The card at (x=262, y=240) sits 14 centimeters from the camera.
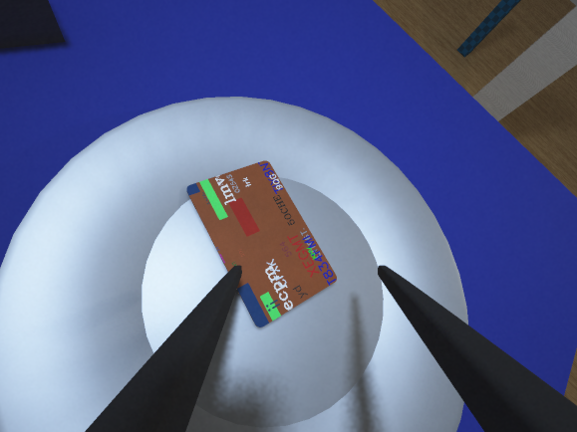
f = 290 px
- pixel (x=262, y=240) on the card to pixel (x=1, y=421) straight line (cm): 10
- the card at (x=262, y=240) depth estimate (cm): 14
